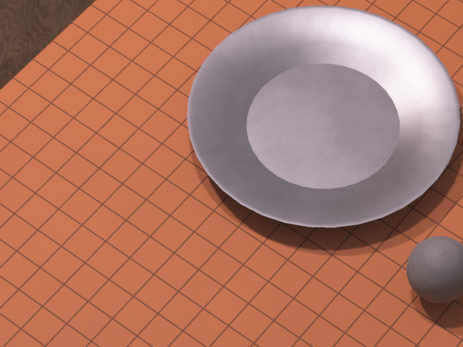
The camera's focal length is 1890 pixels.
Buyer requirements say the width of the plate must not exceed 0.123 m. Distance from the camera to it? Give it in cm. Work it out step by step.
Actual size ≈ 18.4 cm
Endpoints: (187, 112), (459, 119)
Size in pixels = sqrt((459 - 187)^2 + (119 - 112)^2) = 272 px
Depth = focal length * actual size / size in pixels = 1890 * 18.4 / 272 = 127.9 cm
